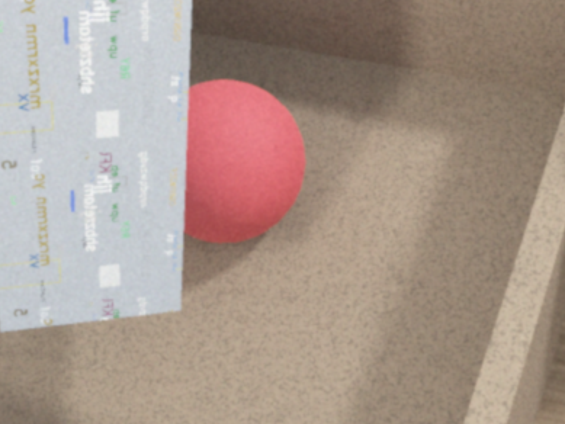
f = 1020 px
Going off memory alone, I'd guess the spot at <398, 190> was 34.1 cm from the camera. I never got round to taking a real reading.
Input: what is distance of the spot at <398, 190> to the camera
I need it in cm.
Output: ~43.6 cm.
